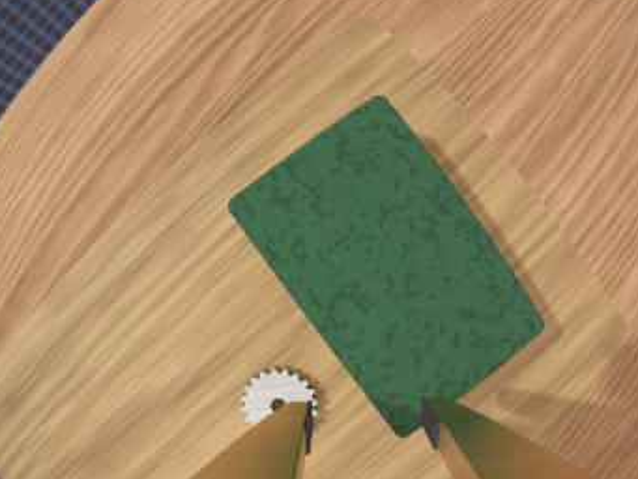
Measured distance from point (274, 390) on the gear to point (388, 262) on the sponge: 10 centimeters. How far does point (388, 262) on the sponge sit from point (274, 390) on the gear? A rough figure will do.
10 centimeters.

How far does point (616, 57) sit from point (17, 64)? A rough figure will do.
85 centimeters.

